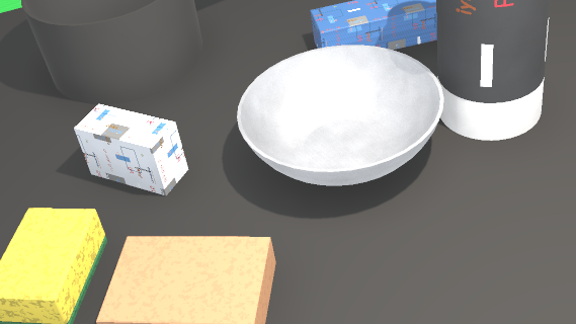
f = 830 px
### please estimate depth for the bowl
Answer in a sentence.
I'd say 29.6 inches.

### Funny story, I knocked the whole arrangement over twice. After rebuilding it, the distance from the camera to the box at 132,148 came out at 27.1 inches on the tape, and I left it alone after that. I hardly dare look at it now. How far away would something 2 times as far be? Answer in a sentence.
It works out to 54.2 inches.

